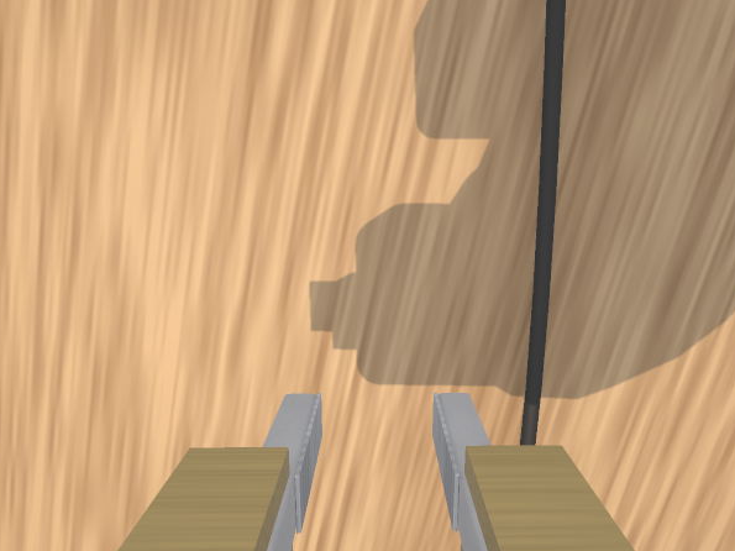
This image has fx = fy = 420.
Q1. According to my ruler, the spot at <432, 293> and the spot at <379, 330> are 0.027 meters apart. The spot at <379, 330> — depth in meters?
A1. 0.177 meters

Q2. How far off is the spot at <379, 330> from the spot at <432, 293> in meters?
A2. 0.027 meters

